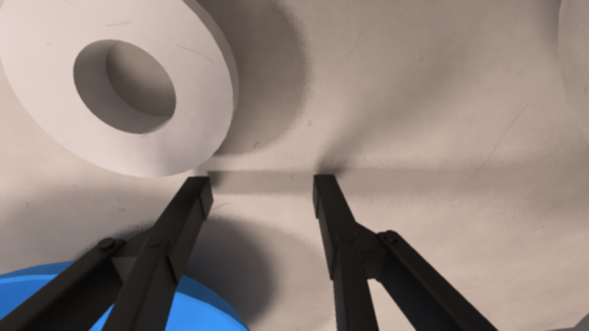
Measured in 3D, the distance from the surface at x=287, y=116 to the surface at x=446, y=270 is 0.17 meters.
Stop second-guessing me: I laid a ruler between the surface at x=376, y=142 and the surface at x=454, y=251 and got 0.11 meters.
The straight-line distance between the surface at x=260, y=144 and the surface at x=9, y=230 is 0.14 meters.
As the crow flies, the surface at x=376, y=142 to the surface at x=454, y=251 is 0.11 meters.
